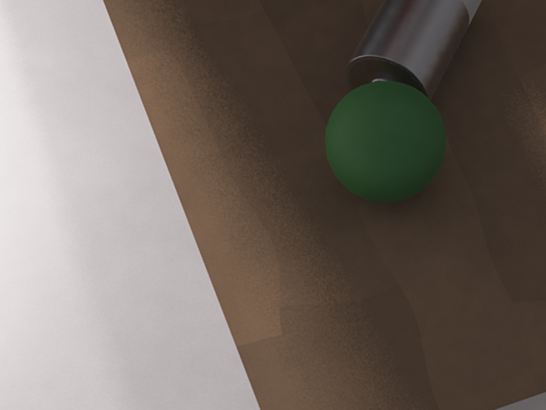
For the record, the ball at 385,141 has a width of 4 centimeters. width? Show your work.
Actual span = 4.0 cm (as stated)
No estimate is needed, so the answer is 4.0 cm.
